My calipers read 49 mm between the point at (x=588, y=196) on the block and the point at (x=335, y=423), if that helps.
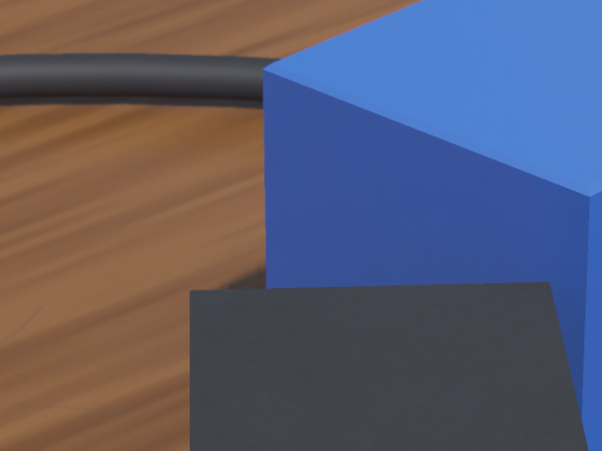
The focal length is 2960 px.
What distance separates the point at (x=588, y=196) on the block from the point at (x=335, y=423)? That's given as 49 mm.
